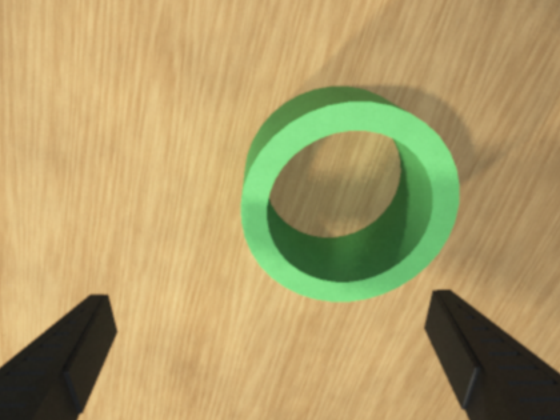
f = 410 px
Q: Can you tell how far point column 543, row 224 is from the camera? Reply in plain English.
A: About 0.252 metres.
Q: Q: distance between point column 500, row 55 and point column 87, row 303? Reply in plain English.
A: ~0.217 metres
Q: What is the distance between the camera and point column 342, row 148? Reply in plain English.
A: Its depth is about 0.228 metres.
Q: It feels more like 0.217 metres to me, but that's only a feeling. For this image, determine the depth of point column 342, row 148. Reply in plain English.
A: Point column 342, row 148 sits about 0.228 metres away.
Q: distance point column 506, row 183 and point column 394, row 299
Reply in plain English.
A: Around 0.096 metres, point to point.
